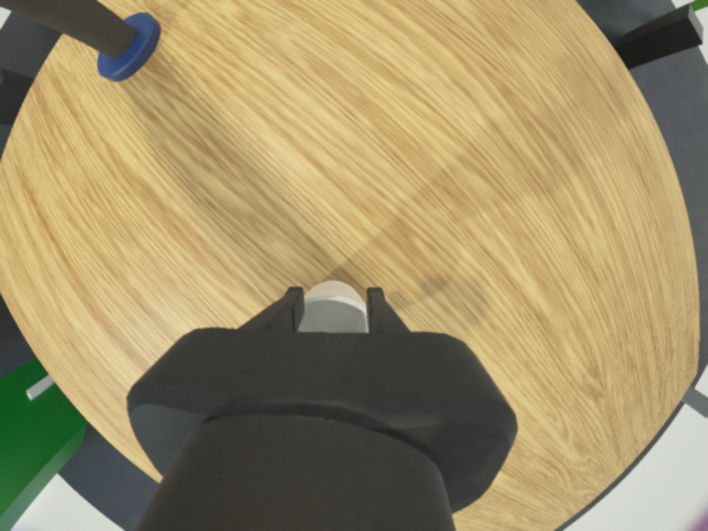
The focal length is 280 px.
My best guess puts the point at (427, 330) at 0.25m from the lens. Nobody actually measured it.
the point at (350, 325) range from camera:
0.254m
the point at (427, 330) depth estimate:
0.262m
